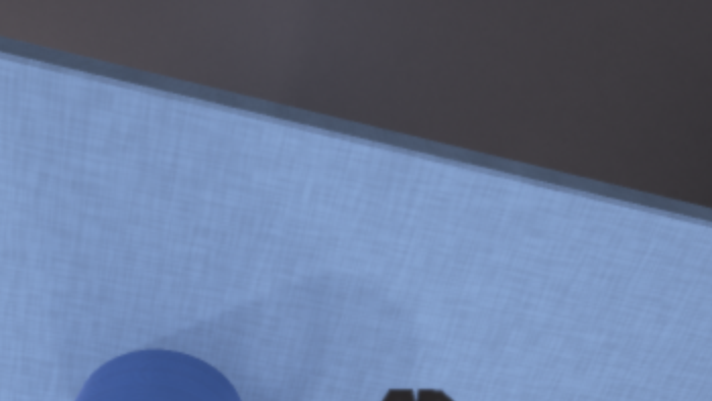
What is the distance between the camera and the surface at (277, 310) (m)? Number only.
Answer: 0.27
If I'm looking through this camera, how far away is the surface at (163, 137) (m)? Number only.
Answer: 0.239
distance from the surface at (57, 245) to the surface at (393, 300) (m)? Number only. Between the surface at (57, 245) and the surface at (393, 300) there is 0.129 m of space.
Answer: 0.129
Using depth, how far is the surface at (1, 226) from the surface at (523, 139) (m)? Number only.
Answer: 0.798
